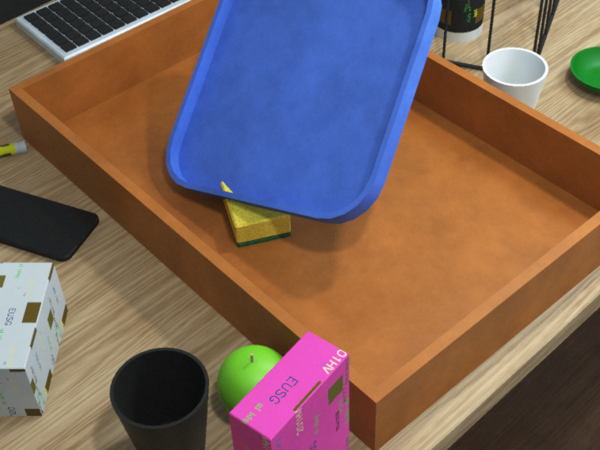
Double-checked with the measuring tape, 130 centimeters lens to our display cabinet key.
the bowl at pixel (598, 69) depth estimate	126.8 centimeters
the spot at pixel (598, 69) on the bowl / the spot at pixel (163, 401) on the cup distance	71.4 centimeters
